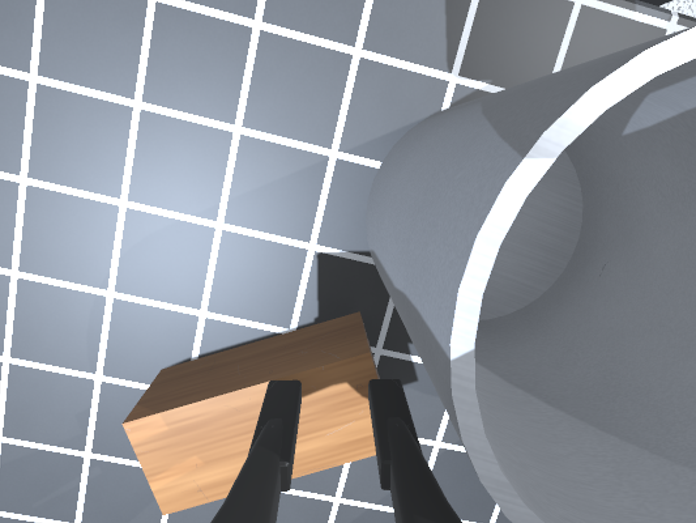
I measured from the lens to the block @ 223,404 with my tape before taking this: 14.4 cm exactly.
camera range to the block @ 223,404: 14.4 cm
